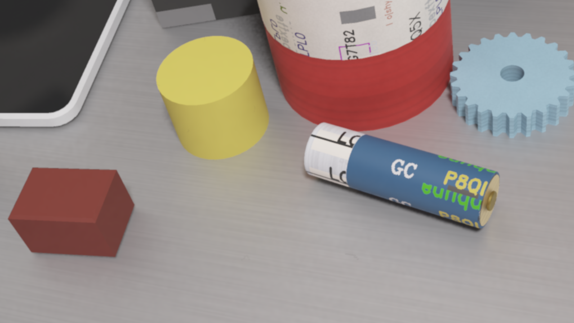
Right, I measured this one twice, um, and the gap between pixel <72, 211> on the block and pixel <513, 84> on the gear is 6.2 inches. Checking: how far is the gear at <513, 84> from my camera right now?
11.8 inches
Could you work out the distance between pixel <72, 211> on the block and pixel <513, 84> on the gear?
6.2 inches
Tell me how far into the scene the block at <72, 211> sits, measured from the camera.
11.1 inches
